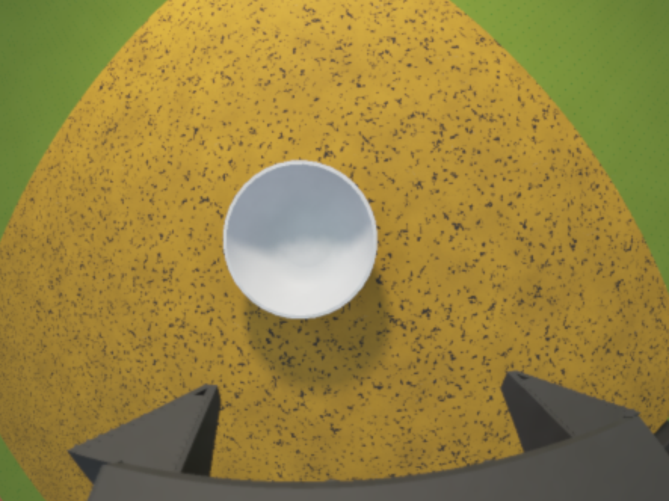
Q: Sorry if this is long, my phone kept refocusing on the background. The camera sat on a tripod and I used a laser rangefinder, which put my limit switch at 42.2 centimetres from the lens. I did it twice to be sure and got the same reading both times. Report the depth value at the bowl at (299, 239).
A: 32.7 centimetres
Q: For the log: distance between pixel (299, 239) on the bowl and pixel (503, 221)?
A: 19.8 centimetres
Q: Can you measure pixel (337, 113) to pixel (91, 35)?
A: 176.1 centimetres
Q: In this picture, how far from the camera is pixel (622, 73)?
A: 89.1 centimetres
